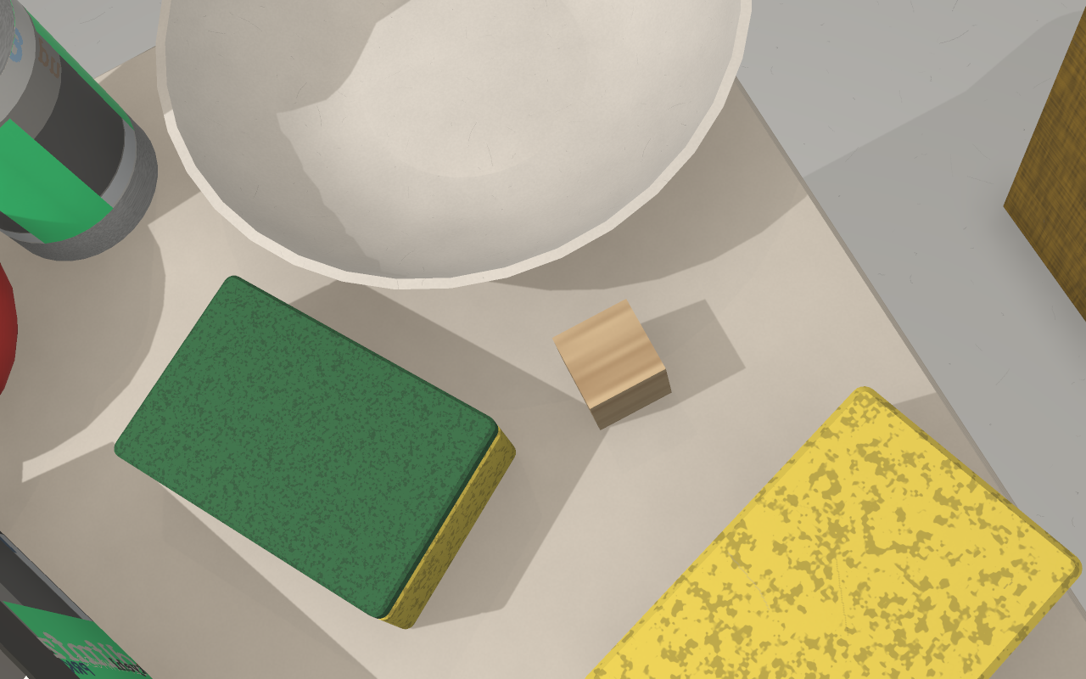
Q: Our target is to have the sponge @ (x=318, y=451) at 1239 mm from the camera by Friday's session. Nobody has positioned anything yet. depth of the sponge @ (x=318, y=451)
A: 344 mm.
